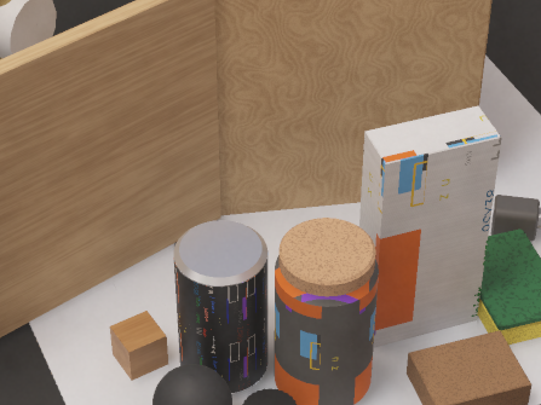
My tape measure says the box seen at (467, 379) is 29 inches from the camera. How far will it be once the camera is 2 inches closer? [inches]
27
